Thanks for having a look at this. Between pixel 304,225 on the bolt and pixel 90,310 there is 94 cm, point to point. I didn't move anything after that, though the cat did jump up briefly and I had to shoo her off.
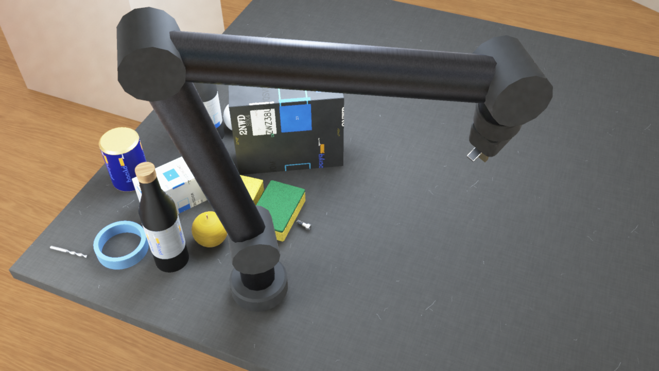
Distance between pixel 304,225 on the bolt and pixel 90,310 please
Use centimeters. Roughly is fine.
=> It comes to 94 cm.
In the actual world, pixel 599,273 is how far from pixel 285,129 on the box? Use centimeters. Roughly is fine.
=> Straight line: 57 cm.
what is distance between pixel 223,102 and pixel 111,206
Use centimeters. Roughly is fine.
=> 33 cm
